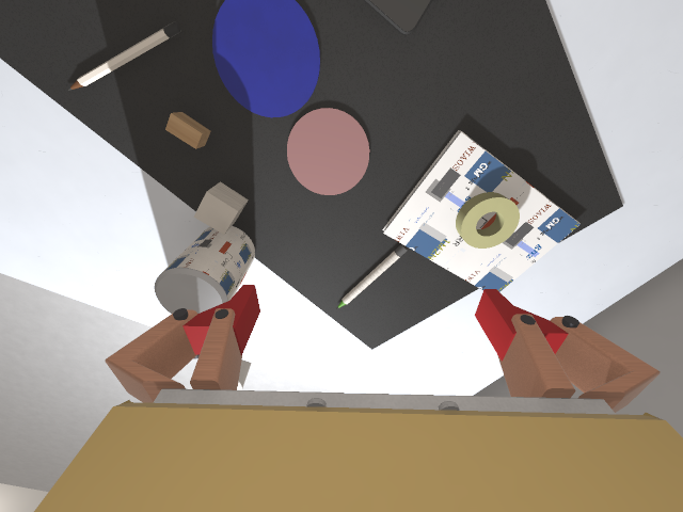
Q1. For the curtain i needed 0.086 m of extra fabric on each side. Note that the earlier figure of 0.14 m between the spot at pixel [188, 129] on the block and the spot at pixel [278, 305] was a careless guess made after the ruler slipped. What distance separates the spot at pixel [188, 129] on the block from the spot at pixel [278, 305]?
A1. They're about 0.267 m apart.

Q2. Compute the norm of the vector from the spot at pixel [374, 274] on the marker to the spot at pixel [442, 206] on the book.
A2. Roughly 0.128 m.

